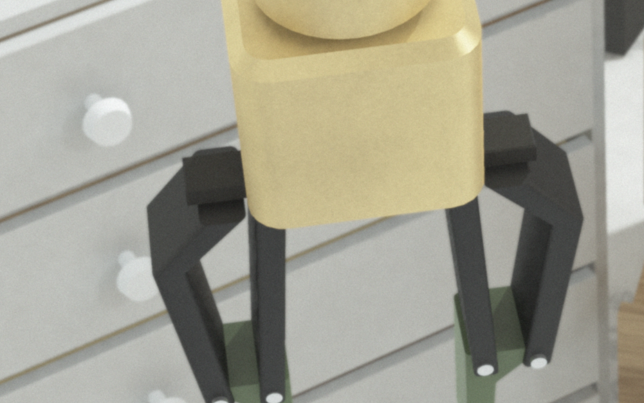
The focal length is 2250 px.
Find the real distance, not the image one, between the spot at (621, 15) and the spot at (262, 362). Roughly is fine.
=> 152 centimeters
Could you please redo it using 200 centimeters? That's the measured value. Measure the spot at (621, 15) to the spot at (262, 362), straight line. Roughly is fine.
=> 200 centimeters
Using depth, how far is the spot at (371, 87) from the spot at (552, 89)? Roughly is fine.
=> 122 centimeters
